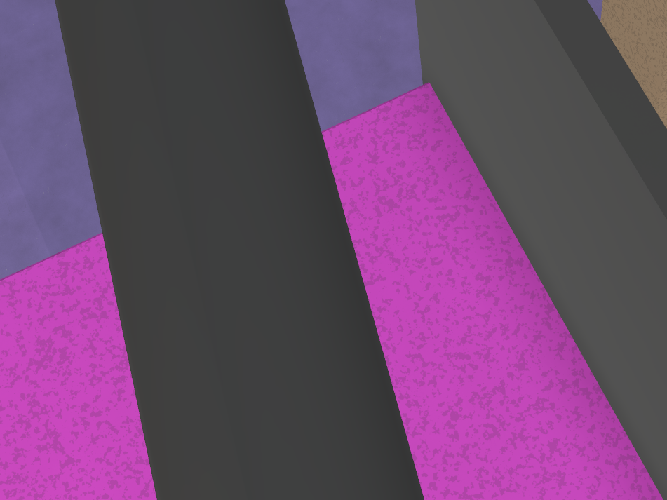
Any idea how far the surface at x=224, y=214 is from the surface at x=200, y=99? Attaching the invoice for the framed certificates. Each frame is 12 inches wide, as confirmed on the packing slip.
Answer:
About 1.3 inches.
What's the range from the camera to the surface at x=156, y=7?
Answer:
About 16.9 inches.
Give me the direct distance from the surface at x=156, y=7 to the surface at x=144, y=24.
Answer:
About 0.2 inches.
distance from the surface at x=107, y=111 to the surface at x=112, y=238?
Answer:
About 1.3 inches.
